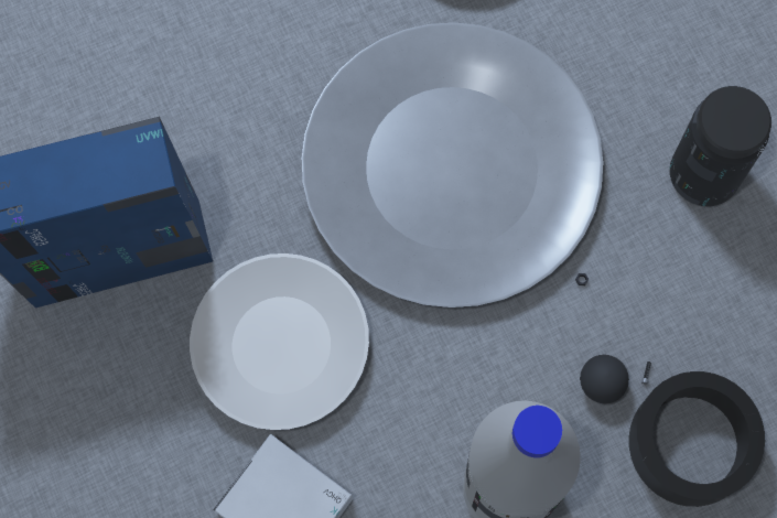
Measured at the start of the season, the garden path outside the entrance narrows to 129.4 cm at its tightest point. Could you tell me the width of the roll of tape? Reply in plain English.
I'd estimate 10.8 cm.
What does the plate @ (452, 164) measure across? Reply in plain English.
I'd put it at 25.8 cm.
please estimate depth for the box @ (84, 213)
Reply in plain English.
Roughly 105 cm from the viewpoint.
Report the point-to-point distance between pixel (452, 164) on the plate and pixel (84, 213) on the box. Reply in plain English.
Approximately 34.8 cm.
